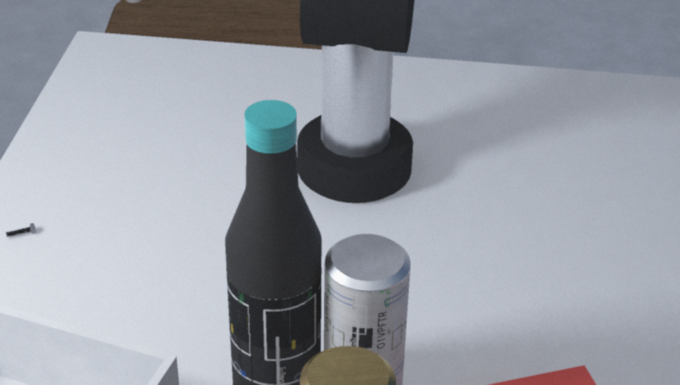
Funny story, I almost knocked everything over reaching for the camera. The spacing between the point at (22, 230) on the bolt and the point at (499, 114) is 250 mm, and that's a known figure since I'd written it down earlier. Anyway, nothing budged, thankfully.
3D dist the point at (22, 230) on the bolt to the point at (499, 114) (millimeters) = 250
